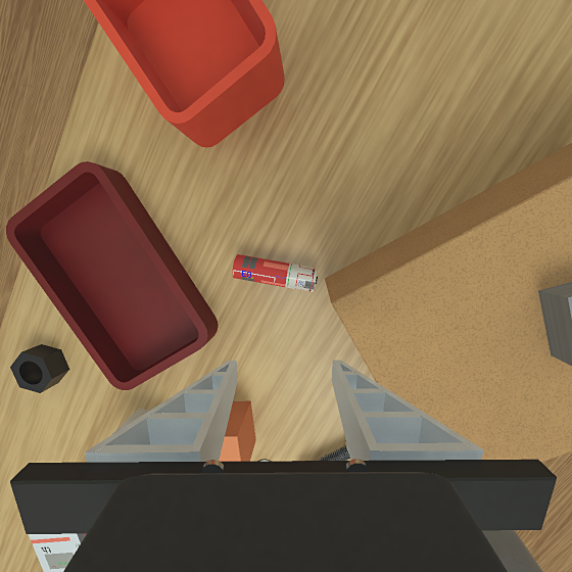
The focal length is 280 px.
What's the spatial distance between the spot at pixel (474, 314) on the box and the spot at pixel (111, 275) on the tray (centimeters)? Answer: 29 centimeters
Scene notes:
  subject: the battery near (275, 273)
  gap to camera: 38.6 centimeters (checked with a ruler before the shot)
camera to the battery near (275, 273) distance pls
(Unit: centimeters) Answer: 38.6 centimeters
